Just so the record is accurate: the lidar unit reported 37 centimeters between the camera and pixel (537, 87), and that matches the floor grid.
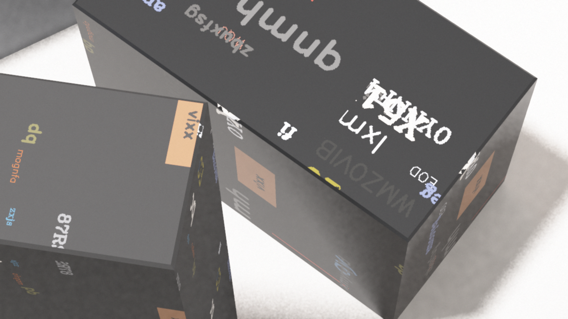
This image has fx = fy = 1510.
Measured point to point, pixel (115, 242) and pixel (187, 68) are 9.3 centimeters apart.
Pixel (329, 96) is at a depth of 30.7 centimeters.
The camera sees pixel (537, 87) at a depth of 37 centimeters.
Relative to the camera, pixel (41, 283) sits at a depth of 23.9 centimeters.
